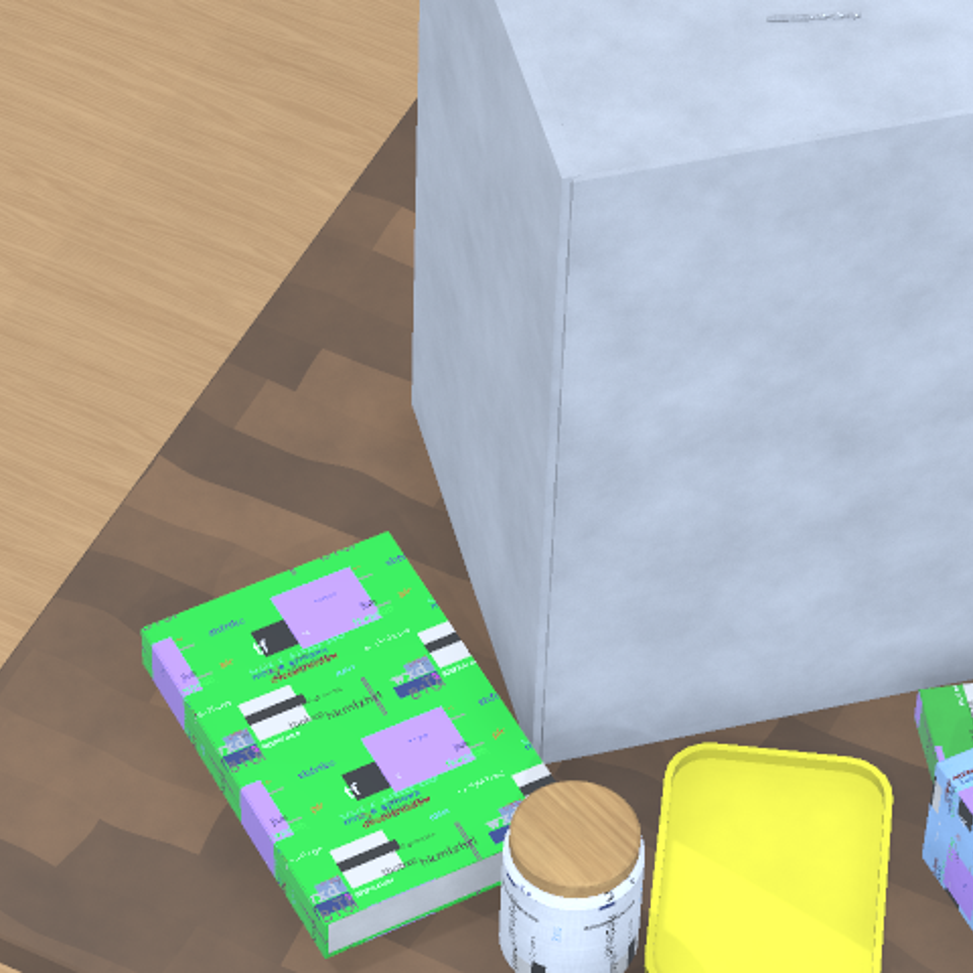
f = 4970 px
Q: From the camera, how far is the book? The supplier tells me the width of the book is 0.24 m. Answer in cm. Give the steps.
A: Real span = 24.0 cm (your figure)
Opposite edges: (233, 810), (475, 661)
Span in pixels = sqrt((475 - 233)**2 + (810 - 661)**2) = 284 px
Distance from the camera = focal length * real span / span in pixels = 4970 * 24.0 / 284 = 420.0 cm
